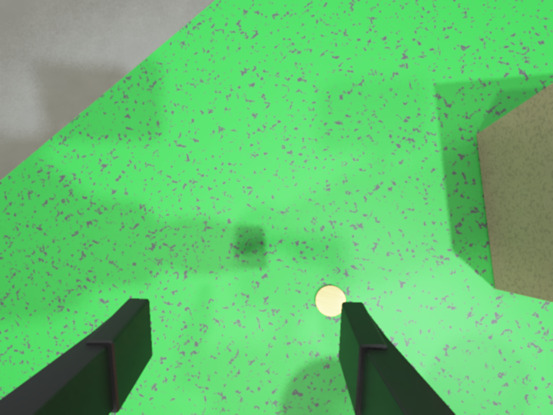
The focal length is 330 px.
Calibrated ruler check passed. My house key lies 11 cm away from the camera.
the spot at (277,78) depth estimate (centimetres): 22.4
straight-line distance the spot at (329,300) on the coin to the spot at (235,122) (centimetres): 13.3
